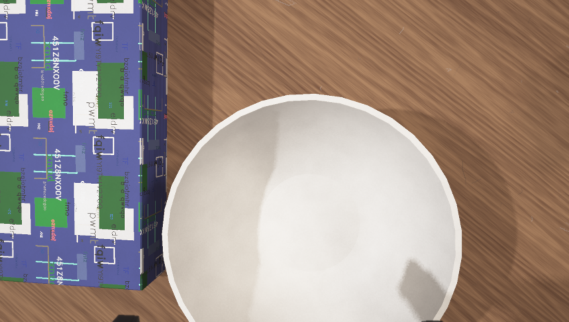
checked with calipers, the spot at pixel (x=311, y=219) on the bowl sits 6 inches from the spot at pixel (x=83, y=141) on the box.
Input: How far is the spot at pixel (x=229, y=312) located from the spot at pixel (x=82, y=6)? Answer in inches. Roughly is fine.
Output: I get 8 inches.
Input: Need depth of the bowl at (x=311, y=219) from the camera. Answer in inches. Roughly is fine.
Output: Depth: 10 inches.
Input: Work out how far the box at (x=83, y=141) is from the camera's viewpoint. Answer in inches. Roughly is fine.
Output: Depth: 9 inches.
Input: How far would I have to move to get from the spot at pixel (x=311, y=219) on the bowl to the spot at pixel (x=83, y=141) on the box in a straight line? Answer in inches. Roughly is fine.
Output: It's 6 inches.
